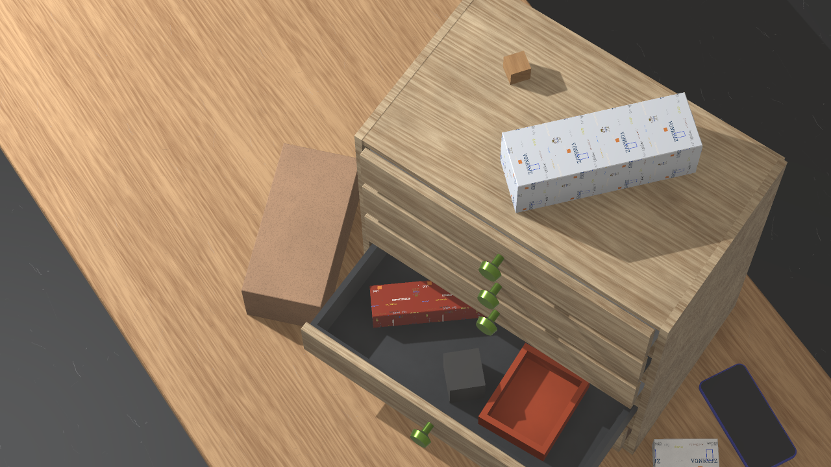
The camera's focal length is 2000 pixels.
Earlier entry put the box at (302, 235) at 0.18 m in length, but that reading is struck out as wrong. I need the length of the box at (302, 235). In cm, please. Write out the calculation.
Depth ≈ 270.3 cm
Edge pixels: (279, 321), (325, 151)
Apparent size = √((325 − 279)² + (321 − 151)²) = 176 px
Physical size = depth × apparent size / focal length = 270.3 × 176 / 2000 = 23.8 cm
